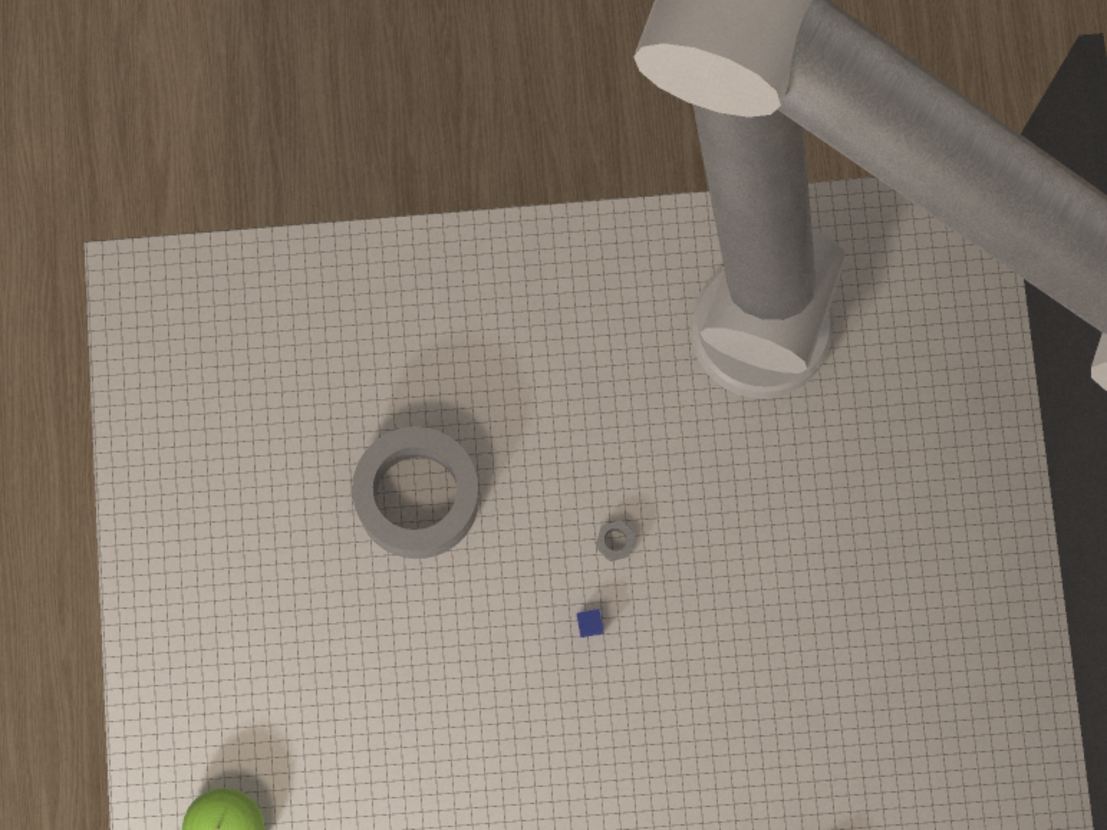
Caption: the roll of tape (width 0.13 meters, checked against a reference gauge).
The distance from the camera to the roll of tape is 2.48 meters.
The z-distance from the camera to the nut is 2.48 meters.
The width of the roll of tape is 0.13 meters.
